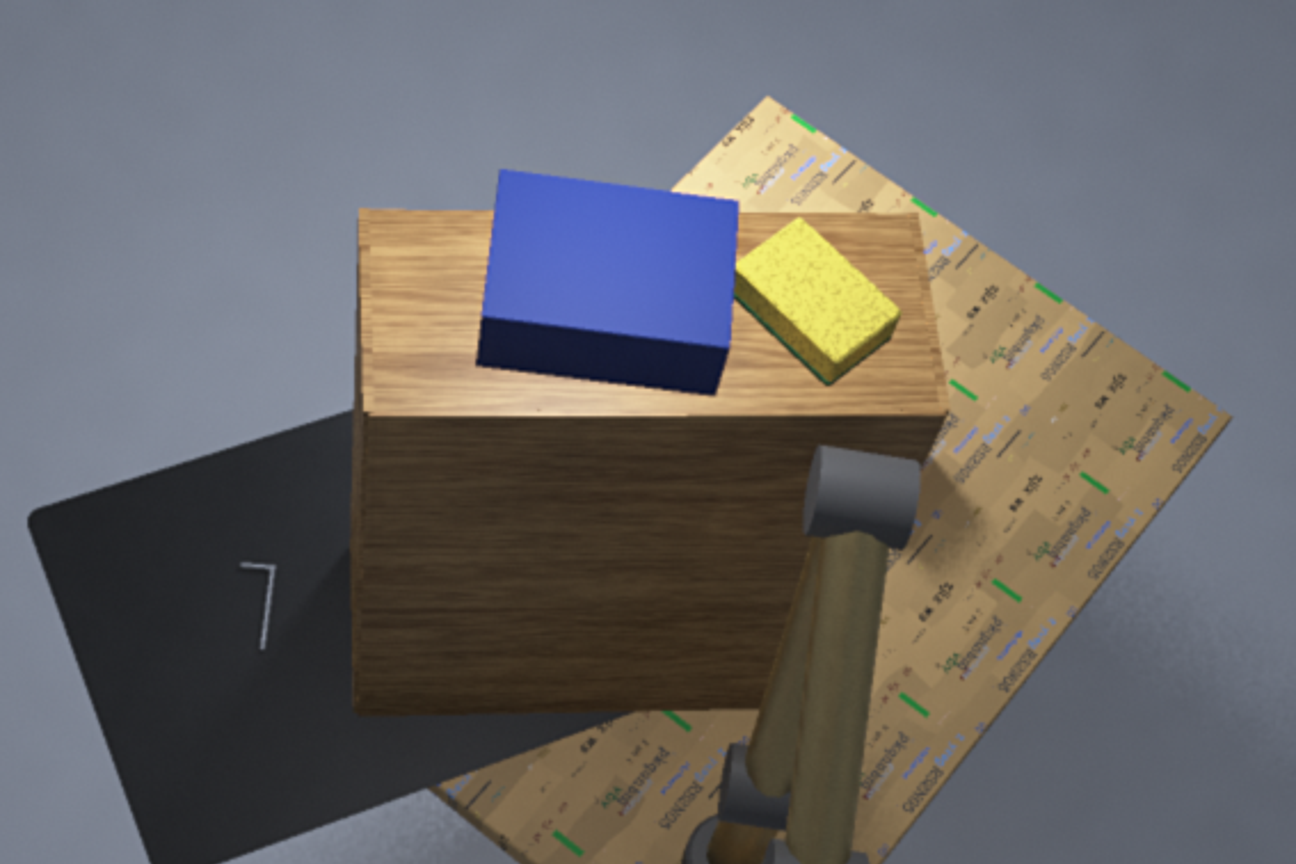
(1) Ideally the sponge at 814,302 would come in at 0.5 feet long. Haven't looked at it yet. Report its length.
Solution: 0.4 feet
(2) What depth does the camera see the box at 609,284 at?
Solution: 4.8 feet
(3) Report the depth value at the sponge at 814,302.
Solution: 5 feet
